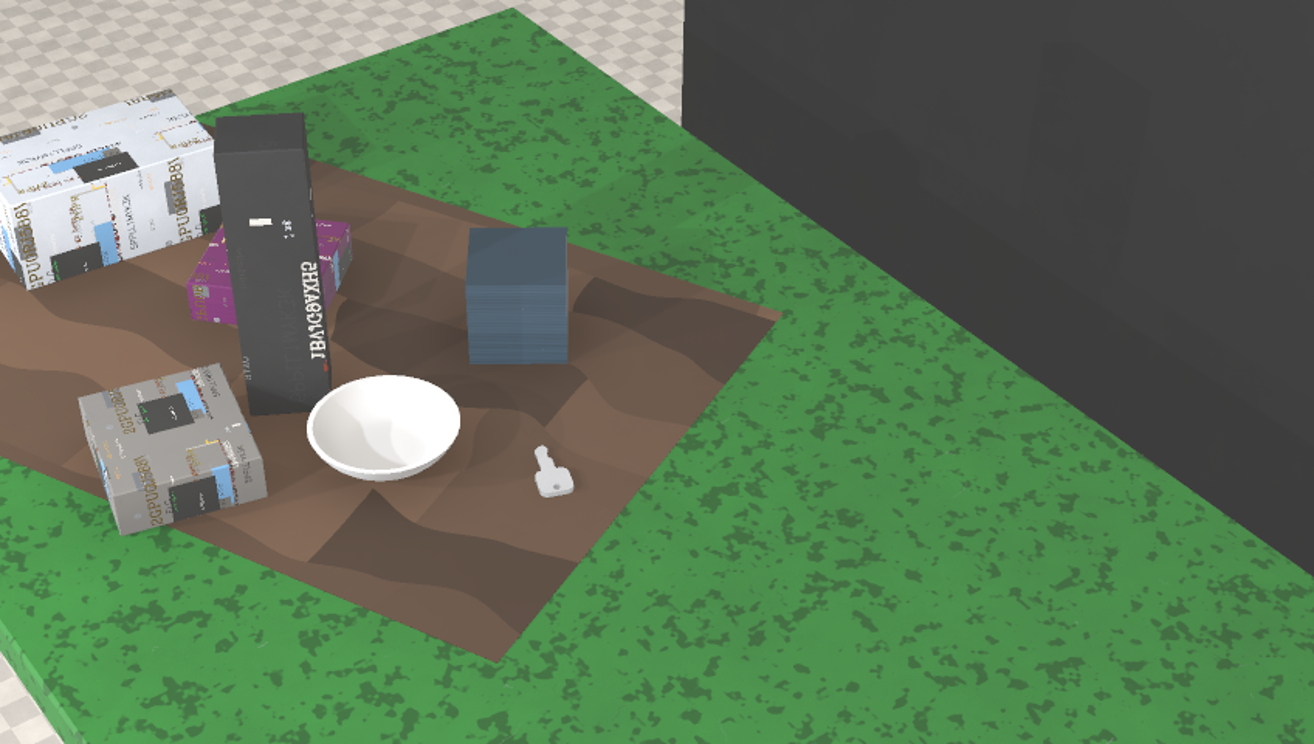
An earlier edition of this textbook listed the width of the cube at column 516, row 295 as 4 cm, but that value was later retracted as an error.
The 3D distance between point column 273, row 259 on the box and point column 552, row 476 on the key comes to 18 cm.
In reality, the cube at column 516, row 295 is 6 cm wide.
